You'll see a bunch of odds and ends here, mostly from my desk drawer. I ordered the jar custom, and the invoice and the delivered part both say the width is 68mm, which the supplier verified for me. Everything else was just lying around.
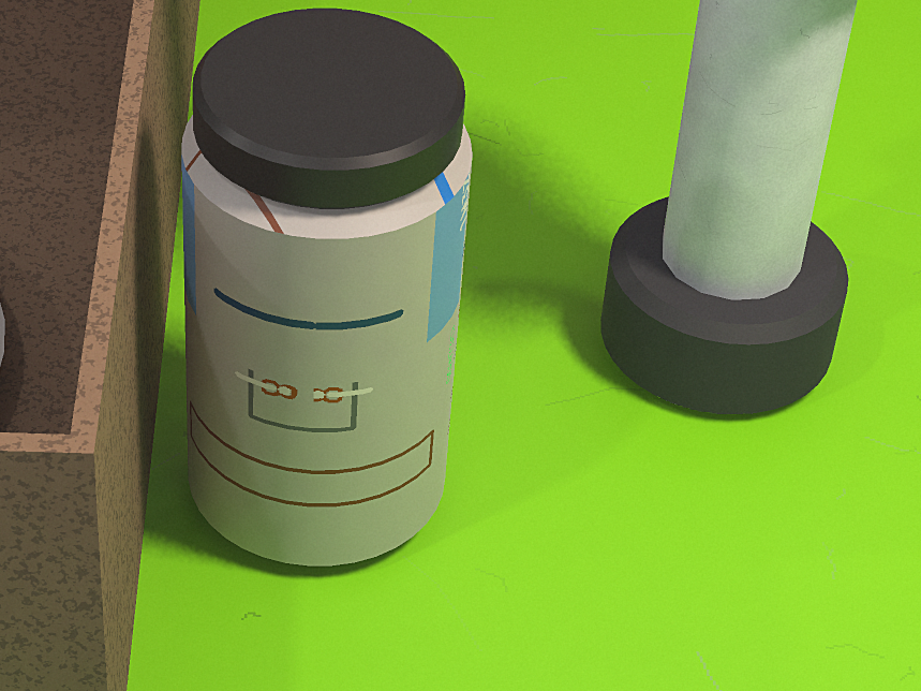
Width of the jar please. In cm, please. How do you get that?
Physical size = 6.8 cm (your figure)
So the width is 6.8 cm.
